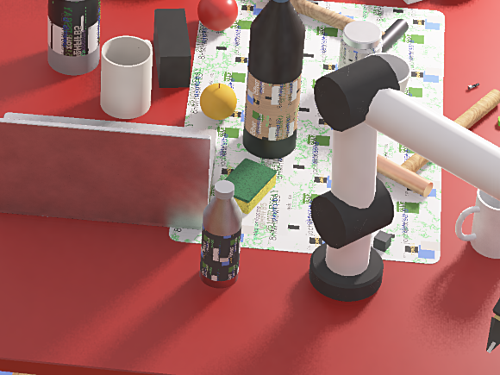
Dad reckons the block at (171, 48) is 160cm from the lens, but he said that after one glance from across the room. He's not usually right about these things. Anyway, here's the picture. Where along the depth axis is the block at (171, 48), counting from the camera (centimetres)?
427
